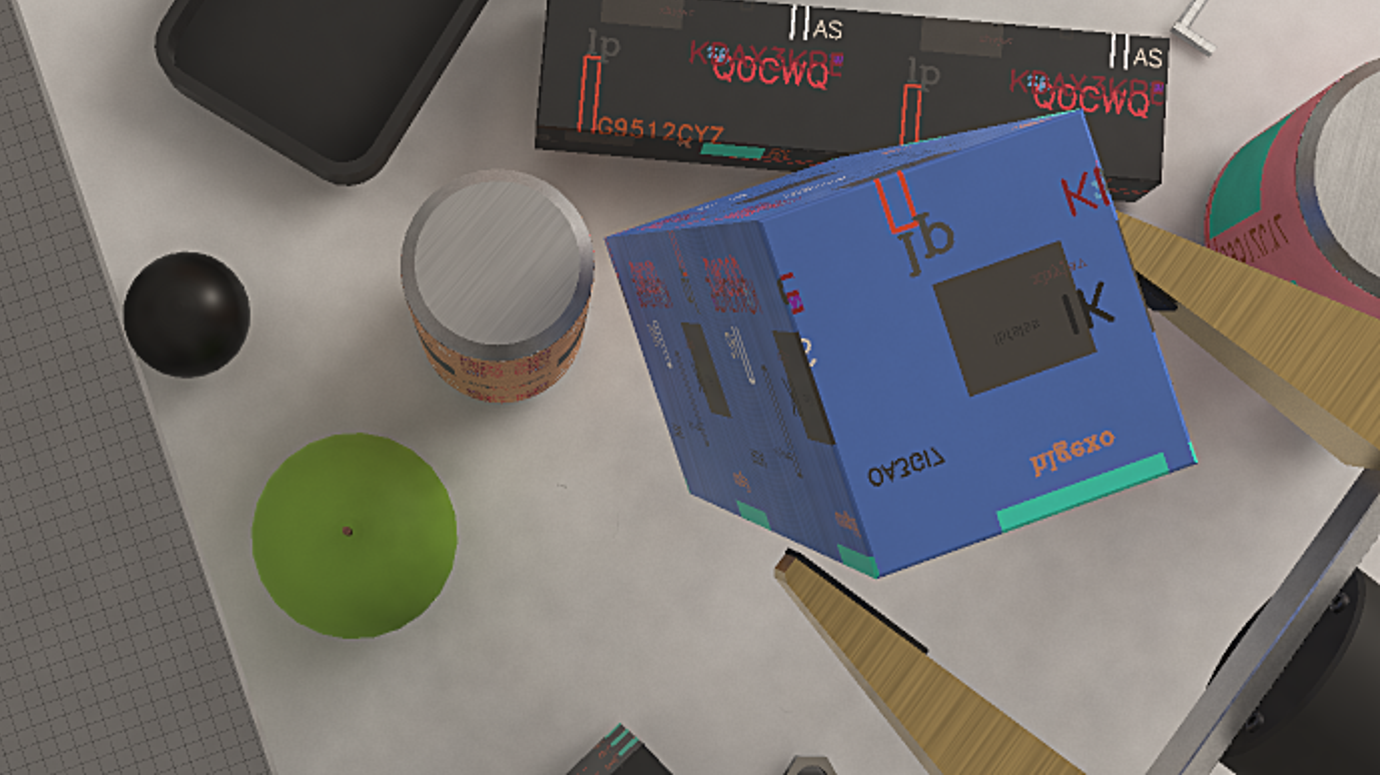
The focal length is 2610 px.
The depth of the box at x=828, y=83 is 814 millimeters.
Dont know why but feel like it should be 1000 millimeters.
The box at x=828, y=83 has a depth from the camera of 814 millimeters.
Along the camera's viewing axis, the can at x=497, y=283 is 708 millimeters out.
